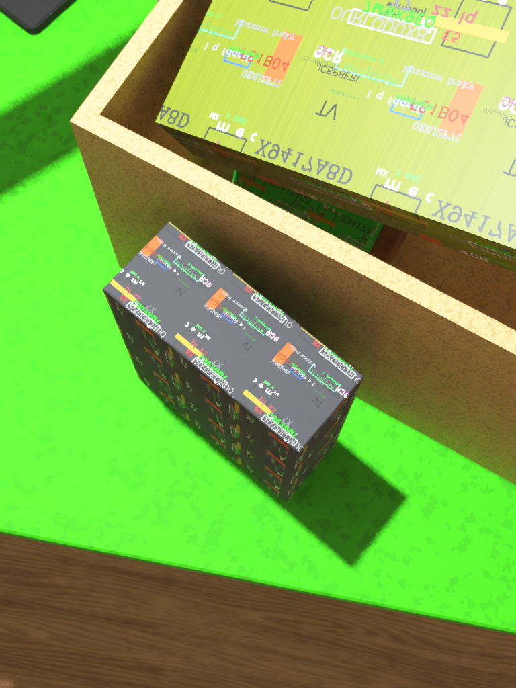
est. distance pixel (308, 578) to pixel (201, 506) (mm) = 97
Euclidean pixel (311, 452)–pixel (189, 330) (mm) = 115
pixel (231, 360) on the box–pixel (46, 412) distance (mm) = 241
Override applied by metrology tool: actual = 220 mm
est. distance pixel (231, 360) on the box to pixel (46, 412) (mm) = 220
